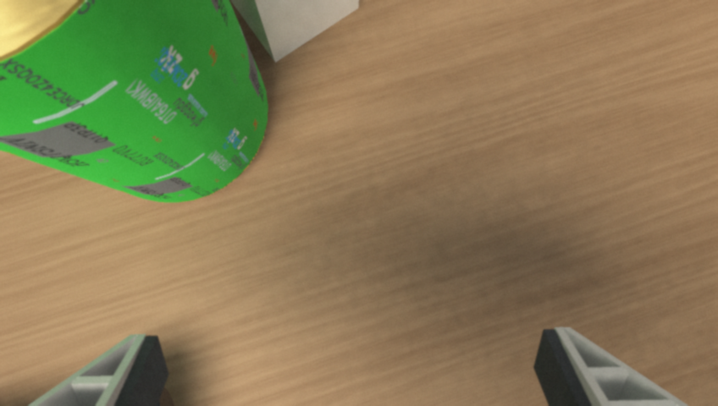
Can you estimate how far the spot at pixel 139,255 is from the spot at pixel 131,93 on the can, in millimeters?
I get 102 mm.
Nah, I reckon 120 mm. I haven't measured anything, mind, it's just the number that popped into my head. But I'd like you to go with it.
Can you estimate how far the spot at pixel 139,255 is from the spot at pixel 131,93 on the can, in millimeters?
My estimate is 102 mm.
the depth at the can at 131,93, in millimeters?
Roughly 89 mm from the viewpoint.
